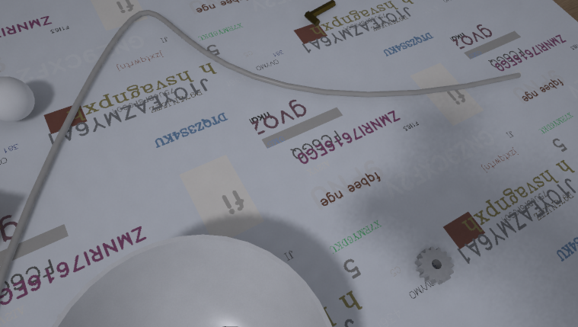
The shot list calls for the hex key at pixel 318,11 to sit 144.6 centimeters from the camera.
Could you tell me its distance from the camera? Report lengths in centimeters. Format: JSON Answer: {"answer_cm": 45.3}
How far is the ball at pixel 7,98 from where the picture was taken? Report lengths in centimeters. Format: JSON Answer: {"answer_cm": 33.1}
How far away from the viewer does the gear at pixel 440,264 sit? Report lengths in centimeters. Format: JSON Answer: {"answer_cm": 32}
